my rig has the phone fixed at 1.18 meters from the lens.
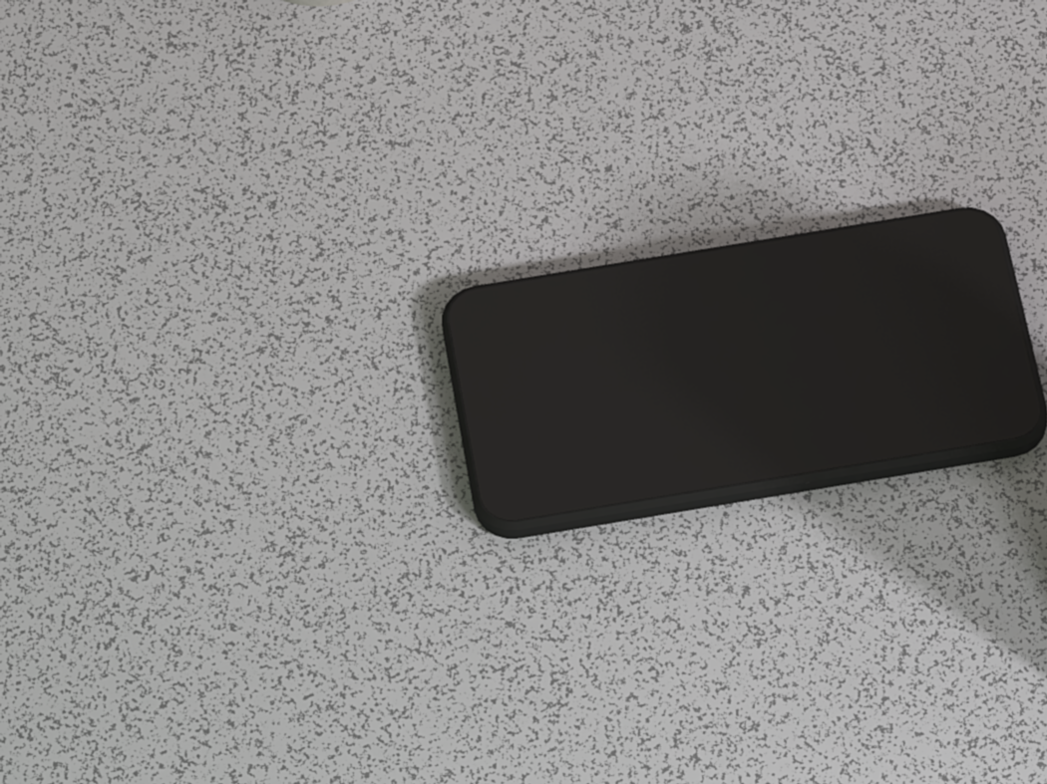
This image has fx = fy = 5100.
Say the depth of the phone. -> 1.18 meters
